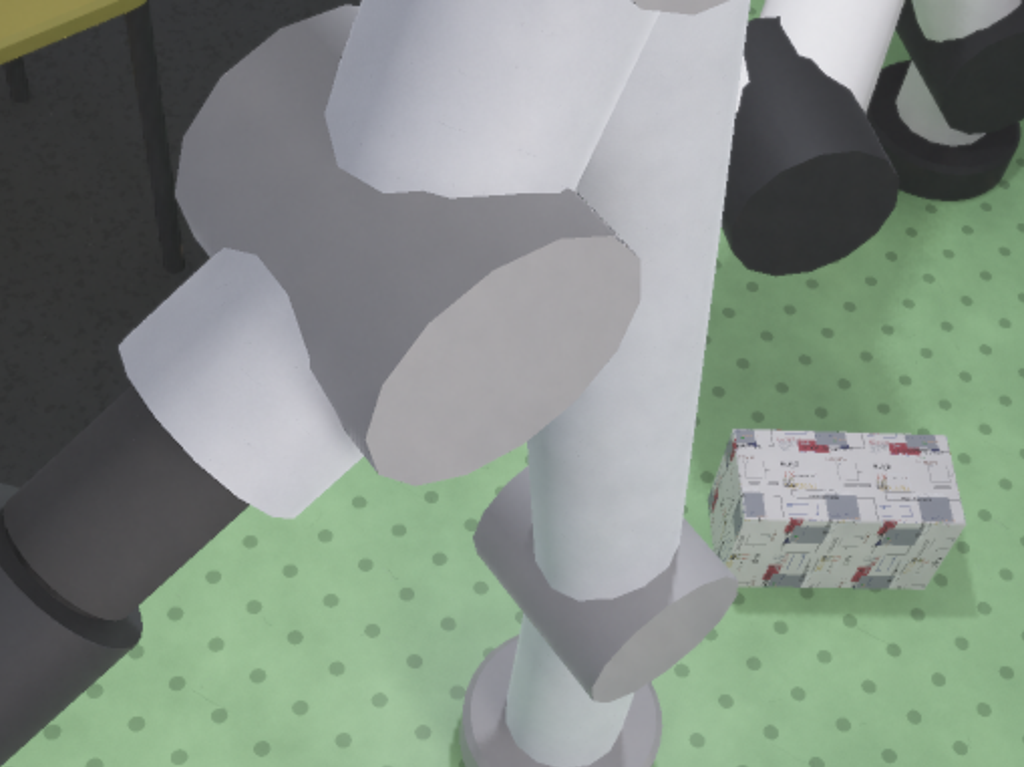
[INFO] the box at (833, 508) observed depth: 85.5 cm
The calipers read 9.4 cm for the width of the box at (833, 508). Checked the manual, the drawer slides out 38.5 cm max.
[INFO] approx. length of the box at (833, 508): 14.9 cm
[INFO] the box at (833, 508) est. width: 9.4 cm
